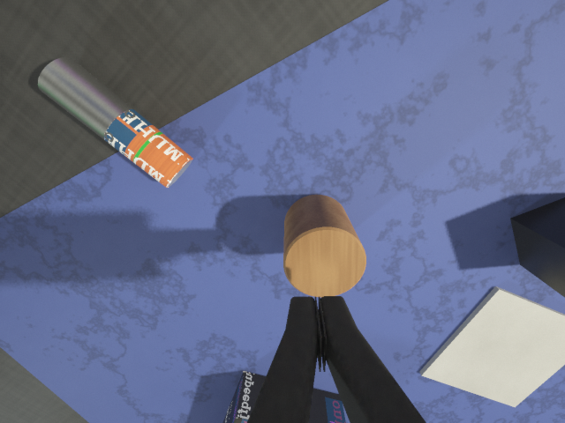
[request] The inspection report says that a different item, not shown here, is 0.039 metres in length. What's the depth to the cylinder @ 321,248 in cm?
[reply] 12.5
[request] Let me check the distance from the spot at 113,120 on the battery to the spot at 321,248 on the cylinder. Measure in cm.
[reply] 11.3
